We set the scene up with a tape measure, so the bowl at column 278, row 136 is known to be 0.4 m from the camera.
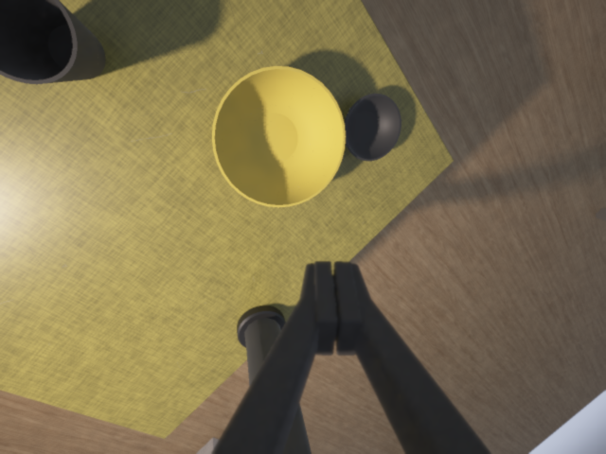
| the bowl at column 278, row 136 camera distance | 0.4 m. |
